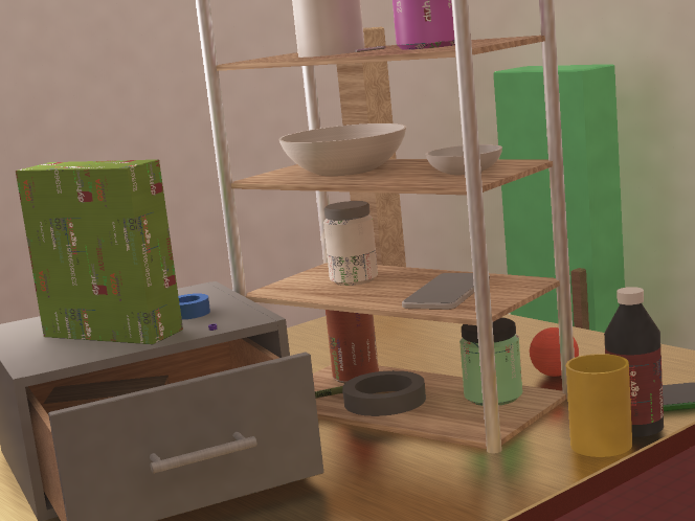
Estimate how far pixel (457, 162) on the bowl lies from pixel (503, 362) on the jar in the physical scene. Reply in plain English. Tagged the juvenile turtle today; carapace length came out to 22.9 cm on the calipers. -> 27 cm or so.
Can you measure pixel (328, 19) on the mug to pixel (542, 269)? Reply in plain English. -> Roughly 205.5 cm in a straight line.
